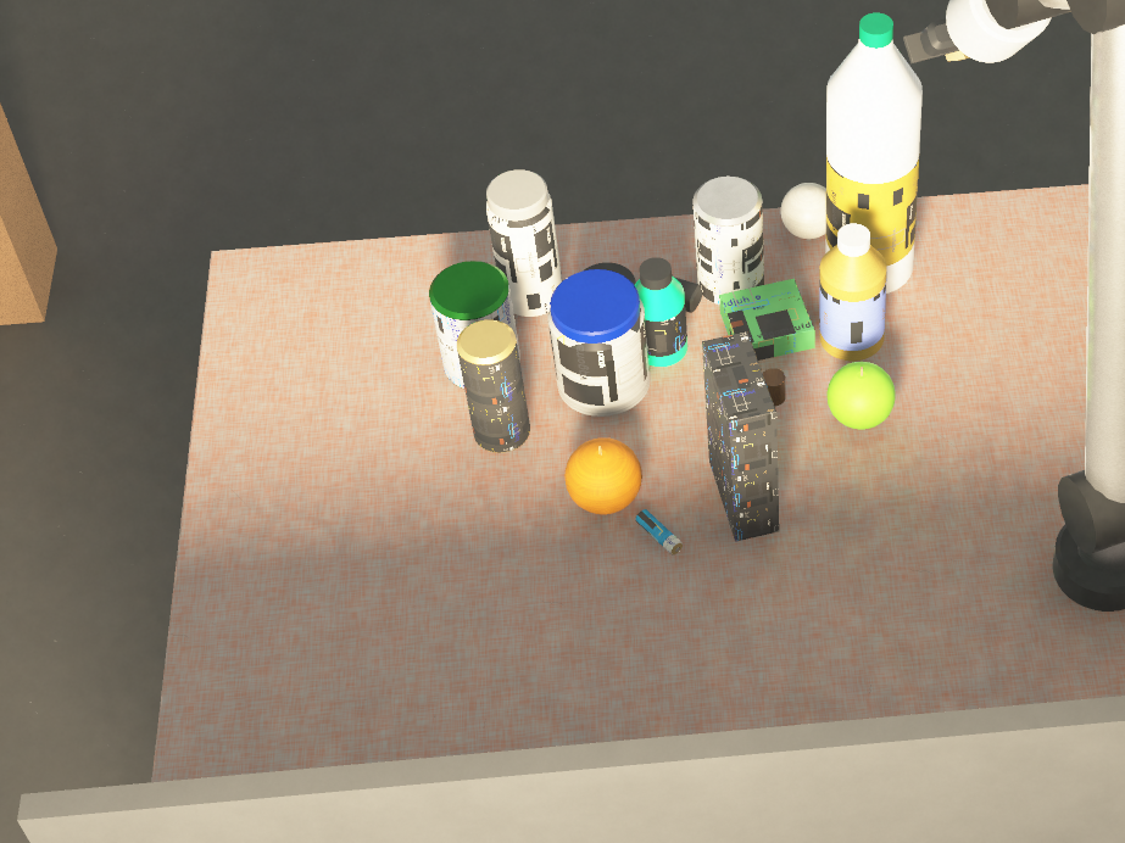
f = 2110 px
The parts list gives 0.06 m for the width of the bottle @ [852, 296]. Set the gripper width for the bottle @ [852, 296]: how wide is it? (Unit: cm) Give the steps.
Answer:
Actual span ≈ 6.0 cm (your figure)
There's nothing to calculate: the width is 6.0 cm.
